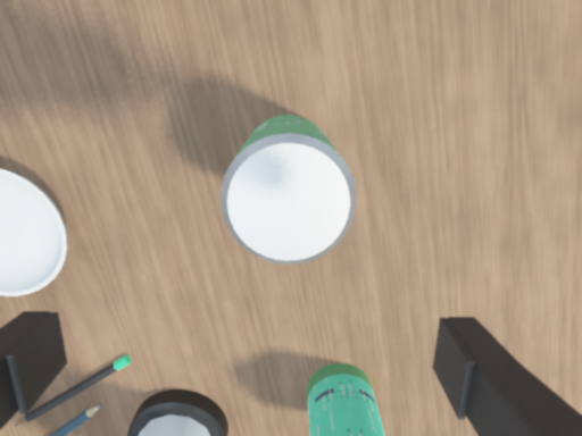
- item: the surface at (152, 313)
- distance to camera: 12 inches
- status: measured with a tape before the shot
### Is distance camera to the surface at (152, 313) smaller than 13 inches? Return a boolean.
True

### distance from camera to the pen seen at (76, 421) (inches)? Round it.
13 inches

